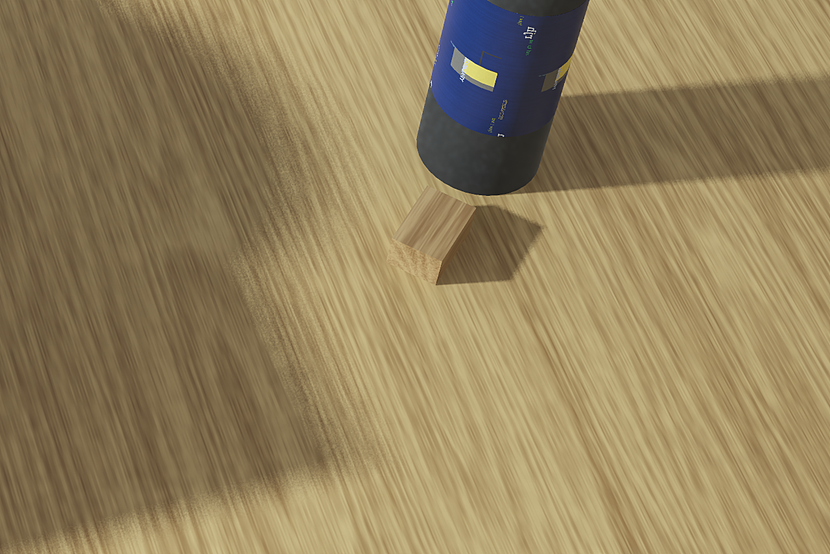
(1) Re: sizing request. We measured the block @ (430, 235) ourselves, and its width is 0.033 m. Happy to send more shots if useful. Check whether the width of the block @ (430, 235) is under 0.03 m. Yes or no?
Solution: no
